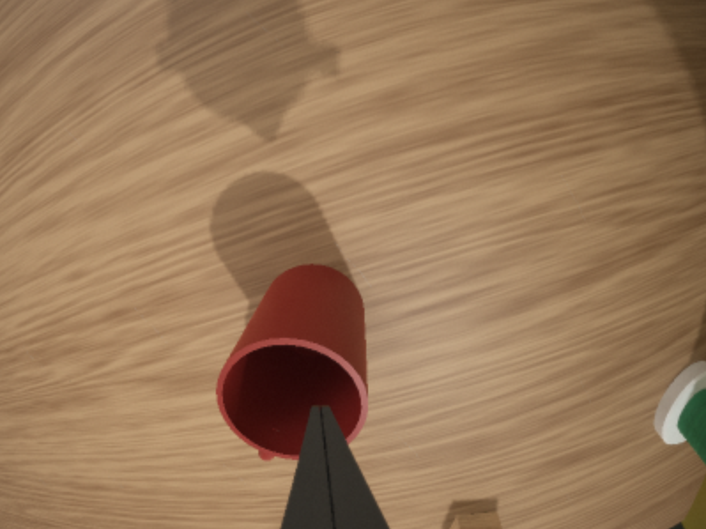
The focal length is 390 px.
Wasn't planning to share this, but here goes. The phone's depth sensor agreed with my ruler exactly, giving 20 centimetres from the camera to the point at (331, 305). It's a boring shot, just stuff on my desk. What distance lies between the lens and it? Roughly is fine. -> According to the information above, 20 centimetres.
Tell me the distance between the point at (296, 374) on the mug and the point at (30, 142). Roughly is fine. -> 28 centimetres
